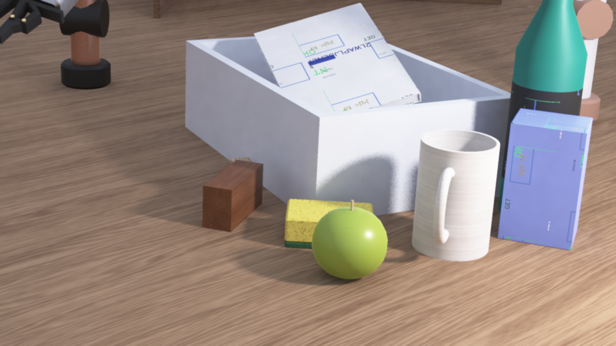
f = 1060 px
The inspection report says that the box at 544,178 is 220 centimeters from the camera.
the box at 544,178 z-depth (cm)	220
